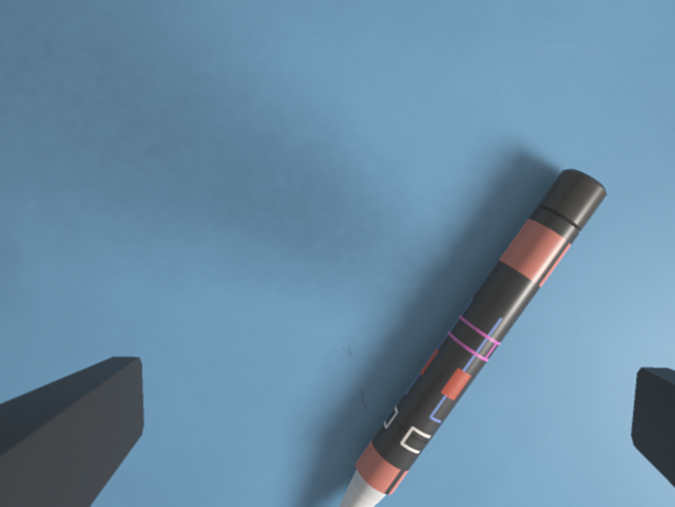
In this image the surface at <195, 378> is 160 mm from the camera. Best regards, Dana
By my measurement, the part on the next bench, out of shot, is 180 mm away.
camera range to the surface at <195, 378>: 160 mm
